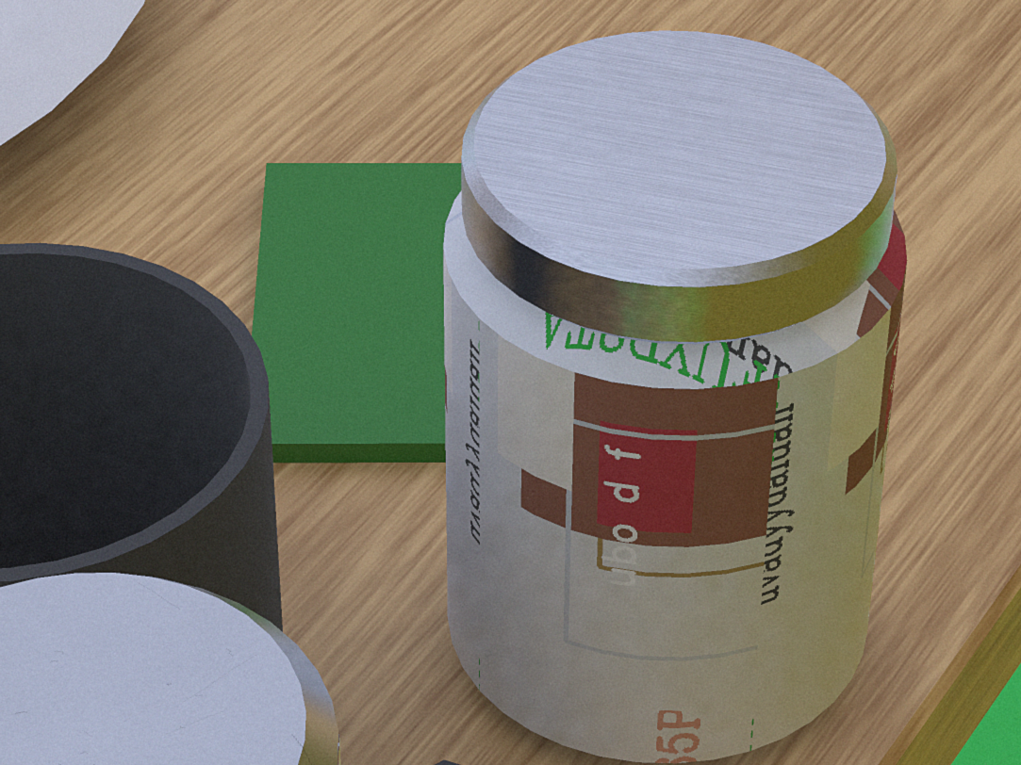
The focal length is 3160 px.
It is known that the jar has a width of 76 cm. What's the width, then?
Roughly 76 millimeters. The 76 cm figure must have the wrong number or unit.
